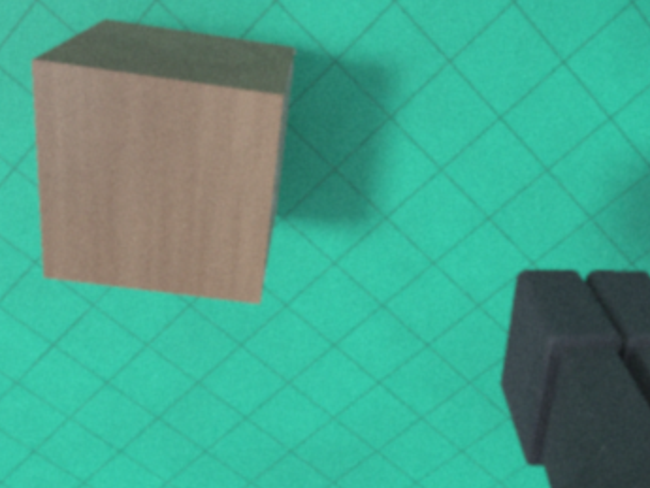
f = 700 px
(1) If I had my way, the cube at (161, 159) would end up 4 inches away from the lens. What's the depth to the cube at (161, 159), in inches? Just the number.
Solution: 5
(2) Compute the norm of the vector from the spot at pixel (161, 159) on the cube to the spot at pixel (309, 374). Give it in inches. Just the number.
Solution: 3
